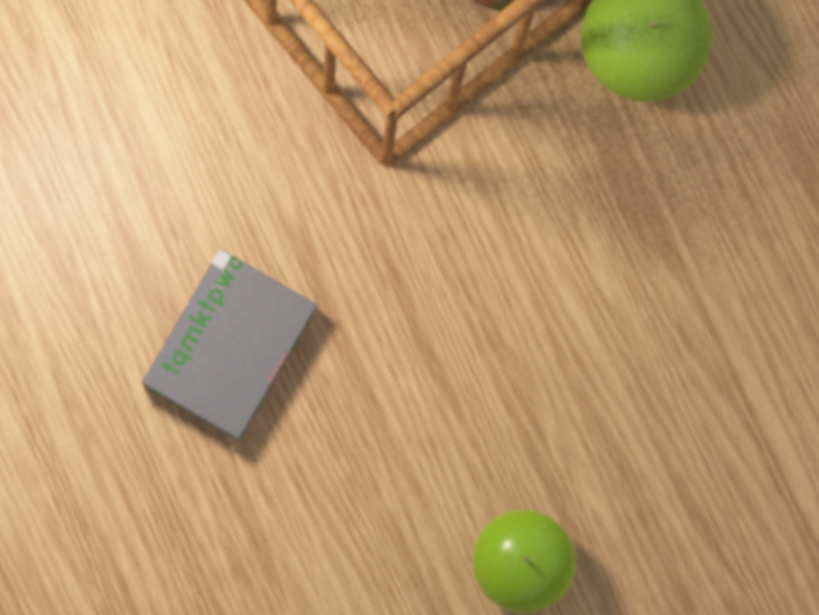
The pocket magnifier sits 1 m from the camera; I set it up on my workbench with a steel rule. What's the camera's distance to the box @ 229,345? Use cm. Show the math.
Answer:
Real size: about 6.7 cm
Edges: (181, 316), (278, 373)
Apparent size = sqrt((278 - 181)^2 + (373 - 316)^2) = 113 px
Focal length: about 3700 px
Depth = focal length * real size / apparent size = 3700 * 6.7 / 113 = 219.4 cm
